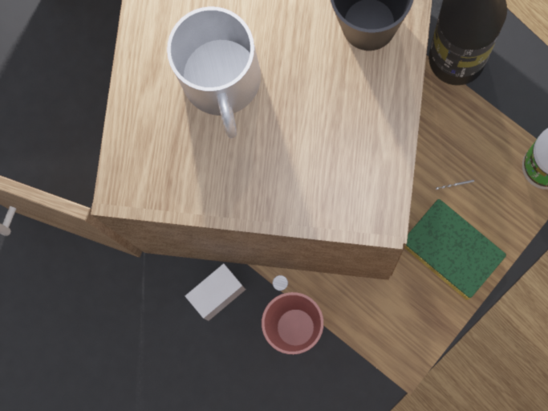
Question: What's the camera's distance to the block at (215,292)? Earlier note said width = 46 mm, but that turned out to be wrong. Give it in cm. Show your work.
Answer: Real span ≈ 4.1 cm
Endpoints: (204, 280), (226, 305)
Span in the image = √((226 − 204)² + (305 − 280)²) = 33 px
Focal length ≈ 1090 px
Distance = focal length × real span ÷ span in the image = 1090 × 4.1 ÷ 33 = 135.4 cm
